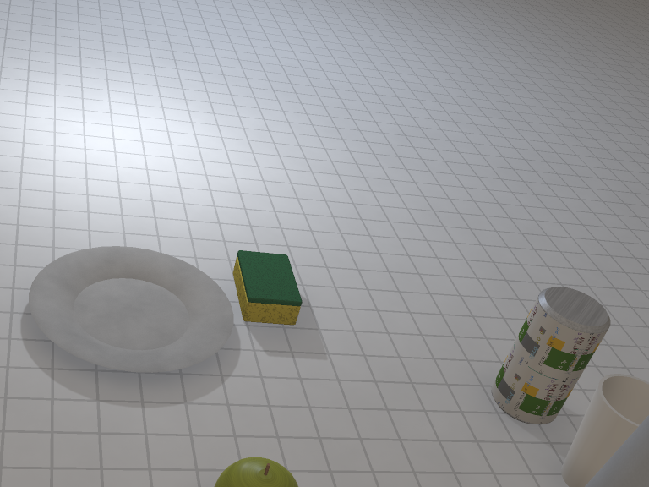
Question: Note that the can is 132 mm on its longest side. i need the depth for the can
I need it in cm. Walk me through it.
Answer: Real size = 13.2 cm (from the question)
Edges: (511, 416), (584, 294)
Size in the image = sqrt((584 - 511)^2 + (416 - 294)^2) = 142 px
Focal length ≈ 840 px
Distance = focal length * real size / size in the image = 840 * 13.2 / 142 = 78.1 cm
